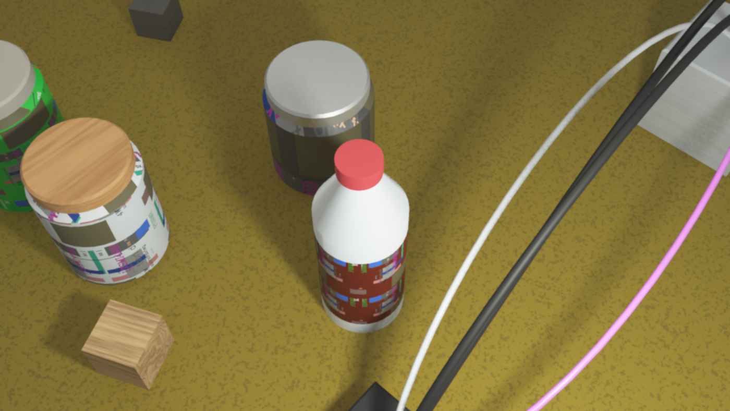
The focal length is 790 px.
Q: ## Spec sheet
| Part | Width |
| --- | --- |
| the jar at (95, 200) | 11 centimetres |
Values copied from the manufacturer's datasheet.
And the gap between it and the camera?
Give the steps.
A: Physical span = 11.0 cm (your figure)
Opposite edges: (48, 232), (146, 169)
Span in the image = sqrt((146 - 48)**2 + (232 - 169)**2) = 117 px
Depth = focal length * physical span / span in the image = 790 * 11.0 / 117 = 74.3 cm
